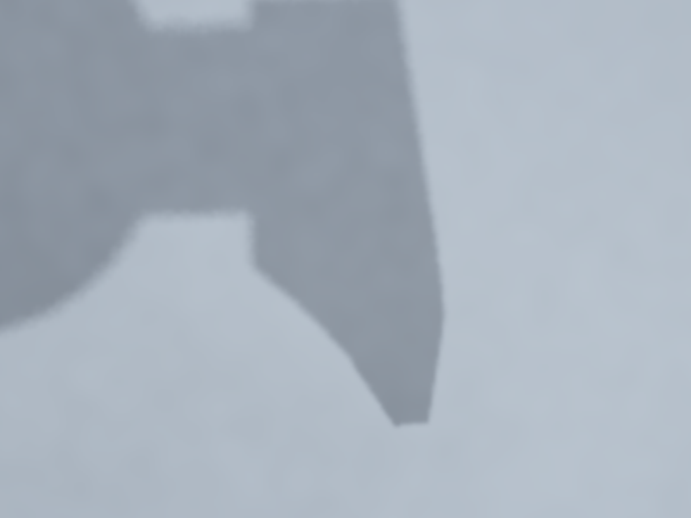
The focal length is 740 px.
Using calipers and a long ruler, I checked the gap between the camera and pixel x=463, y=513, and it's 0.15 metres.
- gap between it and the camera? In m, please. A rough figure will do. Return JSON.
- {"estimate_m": 0.15}
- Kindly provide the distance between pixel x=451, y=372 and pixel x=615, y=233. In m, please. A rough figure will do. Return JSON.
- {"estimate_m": 0.04}
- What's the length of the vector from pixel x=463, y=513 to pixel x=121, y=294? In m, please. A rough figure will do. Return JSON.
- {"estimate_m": 0.08}
